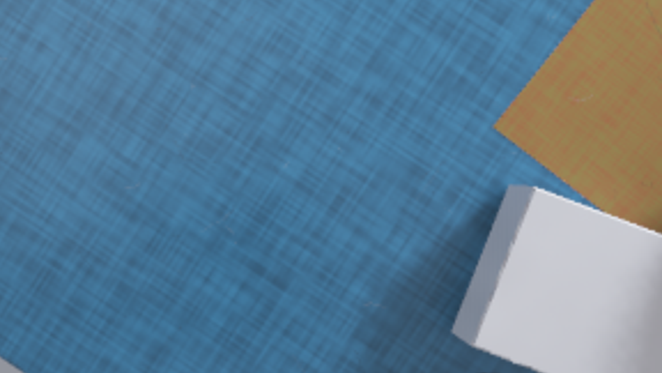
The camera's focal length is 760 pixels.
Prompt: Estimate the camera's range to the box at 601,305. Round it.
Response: 28 cm

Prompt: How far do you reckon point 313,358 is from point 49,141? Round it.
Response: 13 cm

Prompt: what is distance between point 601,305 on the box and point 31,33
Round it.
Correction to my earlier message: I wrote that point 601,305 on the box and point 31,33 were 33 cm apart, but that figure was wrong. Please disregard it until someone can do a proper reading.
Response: 22 cm

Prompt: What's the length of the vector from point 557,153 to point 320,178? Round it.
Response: 8 cm

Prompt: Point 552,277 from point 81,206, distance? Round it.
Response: 16 cm

